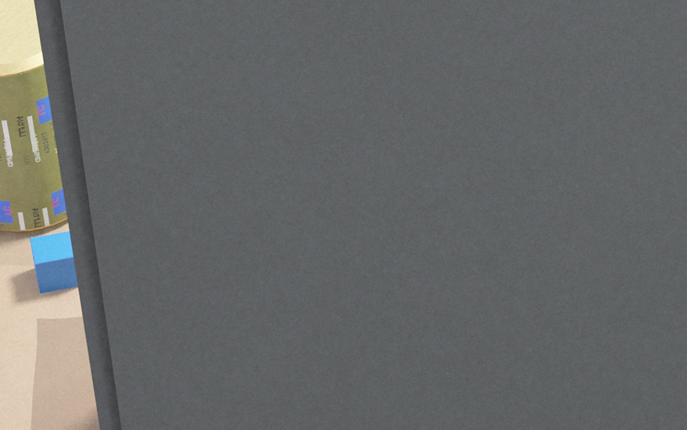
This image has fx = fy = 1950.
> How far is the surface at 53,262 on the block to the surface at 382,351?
~0.559m
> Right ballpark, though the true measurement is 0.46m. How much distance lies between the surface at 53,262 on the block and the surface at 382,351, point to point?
0.46m
